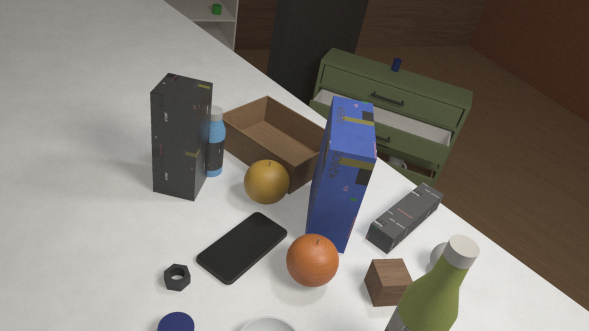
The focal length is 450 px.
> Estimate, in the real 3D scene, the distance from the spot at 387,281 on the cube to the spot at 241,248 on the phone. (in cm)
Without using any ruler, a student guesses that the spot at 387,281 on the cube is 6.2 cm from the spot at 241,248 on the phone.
22
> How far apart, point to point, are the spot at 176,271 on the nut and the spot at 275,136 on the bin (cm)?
40
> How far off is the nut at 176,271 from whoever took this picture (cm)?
62.5
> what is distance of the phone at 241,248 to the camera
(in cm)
67.8
